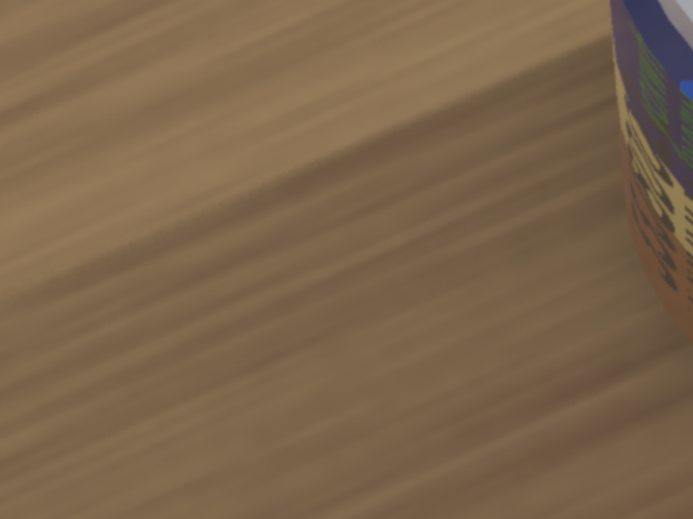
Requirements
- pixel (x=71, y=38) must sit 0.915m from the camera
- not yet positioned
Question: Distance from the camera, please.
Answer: 0.811m

